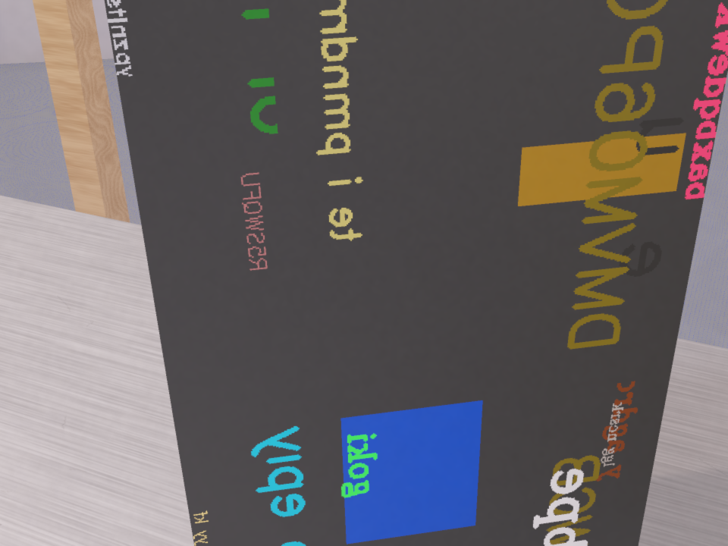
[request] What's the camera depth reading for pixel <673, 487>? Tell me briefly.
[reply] 276 millimetres or so.
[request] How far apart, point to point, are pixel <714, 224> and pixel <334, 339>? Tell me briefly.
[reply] Roughly 2270 millimetres in a straight line.
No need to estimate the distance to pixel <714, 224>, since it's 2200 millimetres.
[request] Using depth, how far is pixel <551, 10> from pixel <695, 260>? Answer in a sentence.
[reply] I get 2055 millimetres.
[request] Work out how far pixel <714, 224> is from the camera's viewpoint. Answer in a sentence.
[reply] The depth is 2200 millimetres.
